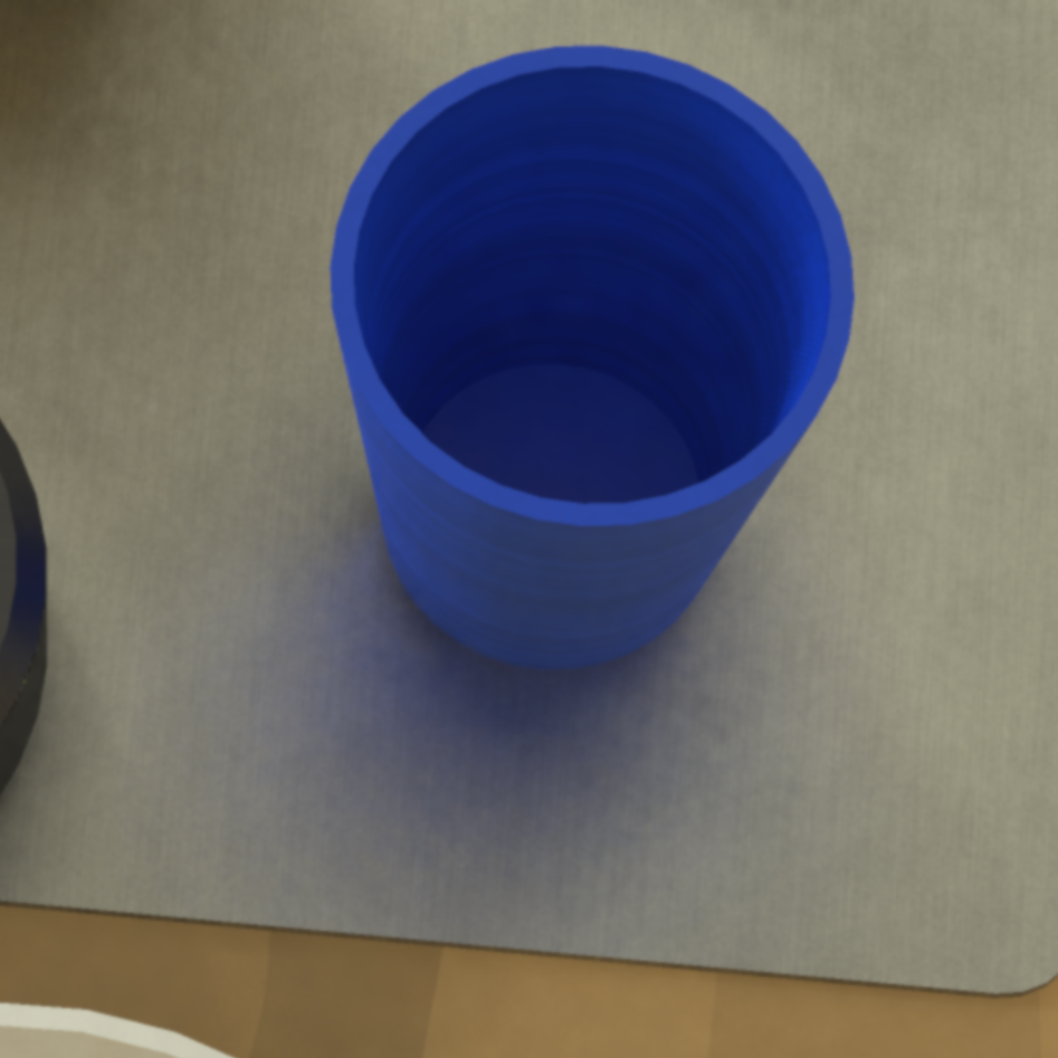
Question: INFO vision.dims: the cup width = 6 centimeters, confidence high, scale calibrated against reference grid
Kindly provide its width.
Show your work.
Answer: Actual span = 6.0 cm (as stated)
So the width is 6.0 cm.
